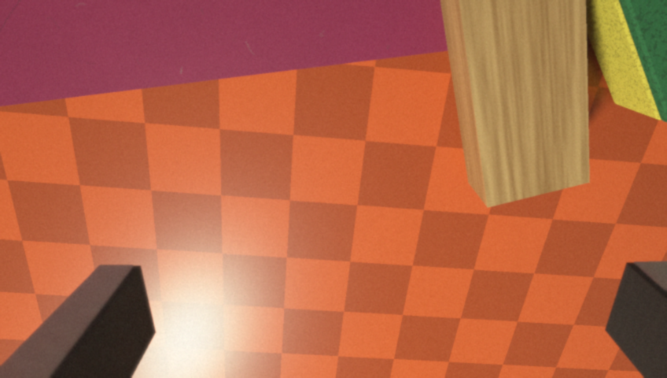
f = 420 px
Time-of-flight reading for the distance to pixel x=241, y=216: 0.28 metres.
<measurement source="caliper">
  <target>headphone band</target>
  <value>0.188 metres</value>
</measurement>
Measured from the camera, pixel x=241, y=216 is 0.28 metres away.
